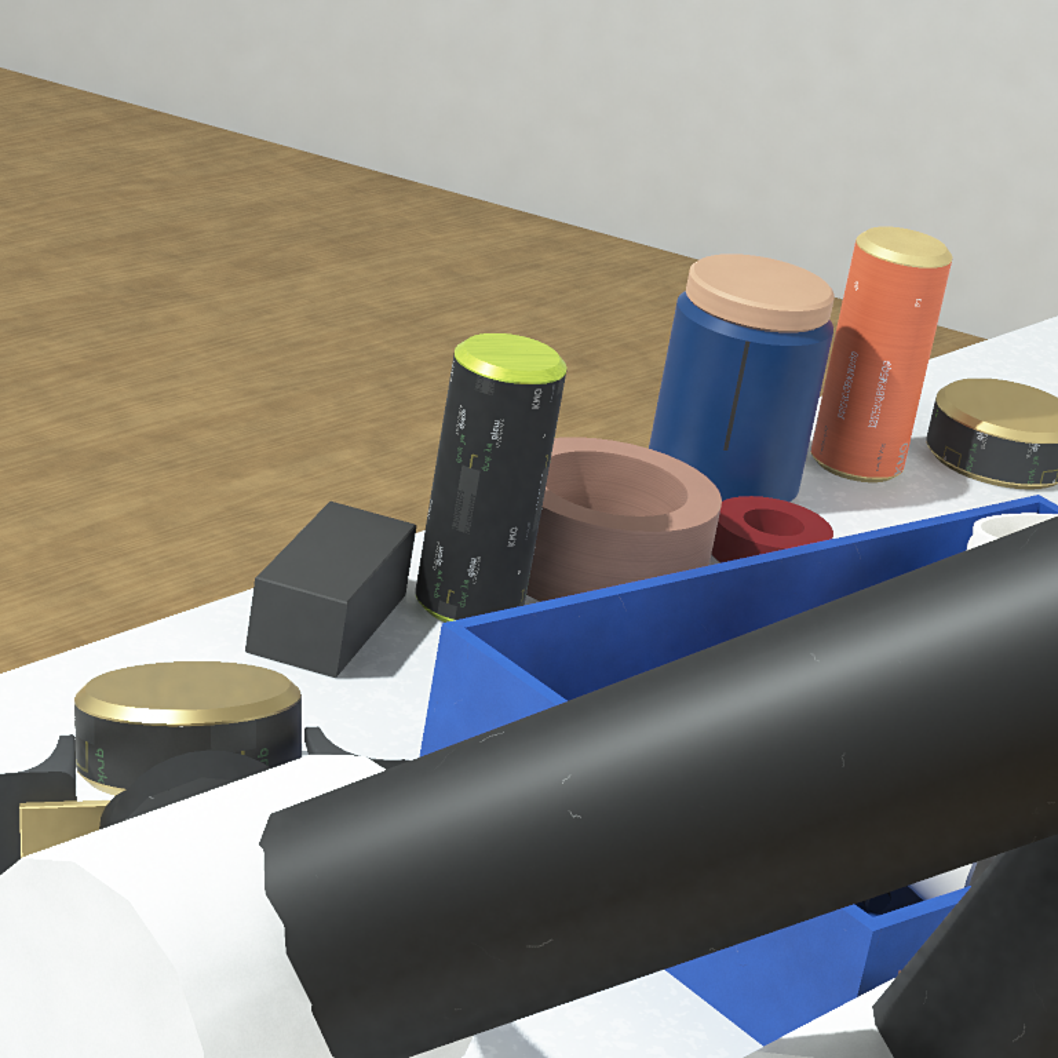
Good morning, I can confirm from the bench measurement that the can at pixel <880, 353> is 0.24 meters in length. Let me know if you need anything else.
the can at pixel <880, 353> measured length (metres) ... 0.24
